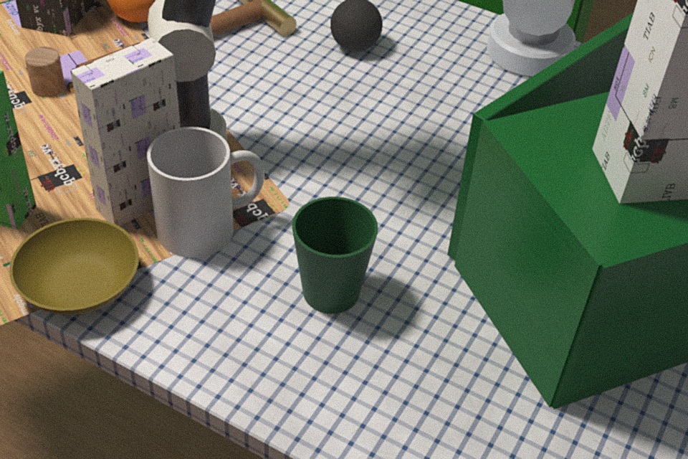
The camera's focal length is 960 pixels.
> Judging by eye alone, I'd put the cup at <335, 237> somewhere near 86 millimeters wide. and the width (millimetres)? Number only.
71
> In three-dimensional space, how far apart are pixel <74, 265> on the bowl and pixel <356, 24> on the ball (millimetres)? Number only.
468
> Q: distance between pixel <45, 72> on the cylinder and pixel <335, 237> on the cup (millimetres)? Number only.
425
